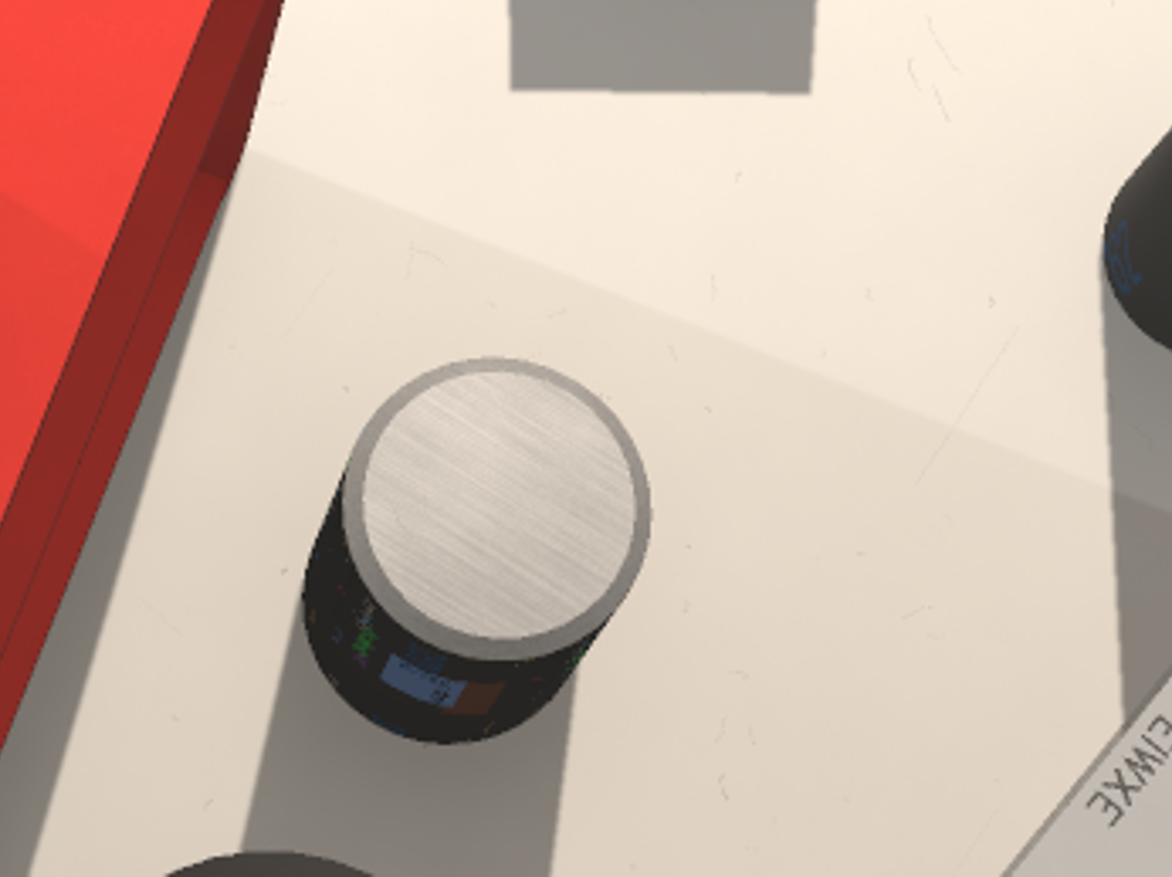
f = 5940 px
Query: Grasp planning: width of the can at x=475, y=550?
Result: 0.06 m
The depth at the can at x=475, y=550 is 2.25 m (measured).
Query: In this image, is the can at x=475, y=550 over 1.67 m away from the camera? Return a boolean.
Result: True
